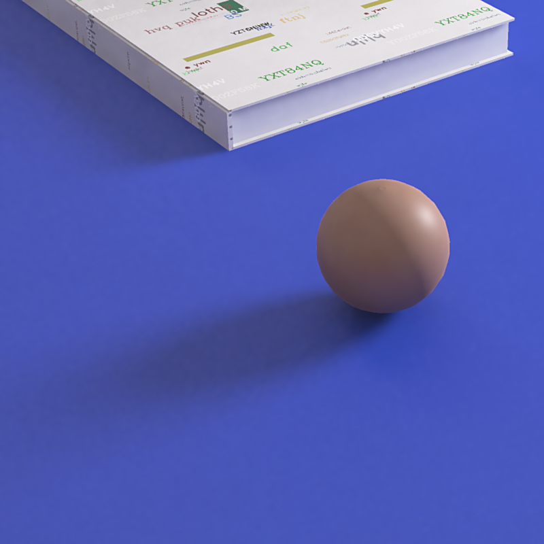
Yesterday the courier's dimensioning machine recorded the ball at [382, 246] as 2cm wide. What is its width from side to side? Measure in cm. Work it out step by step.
Physical size: about 2.0 cm (from the question)
No estimate is needed, so the answer is 2.0 cm.
